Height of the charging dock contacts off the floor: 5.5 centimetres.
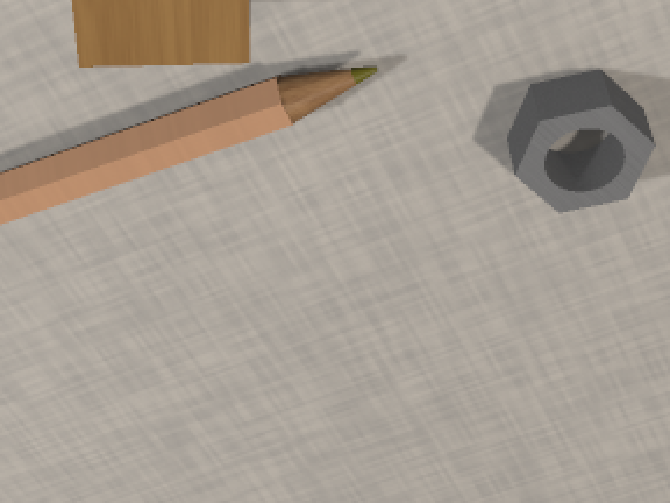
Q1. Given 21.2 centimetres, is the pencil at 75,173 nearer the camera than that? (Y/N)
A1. N

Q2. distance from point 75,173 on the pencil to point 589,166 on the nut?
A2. approximately 8.3 centimetres

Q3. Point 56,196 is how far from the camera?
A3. approximately 25.8 centimetres

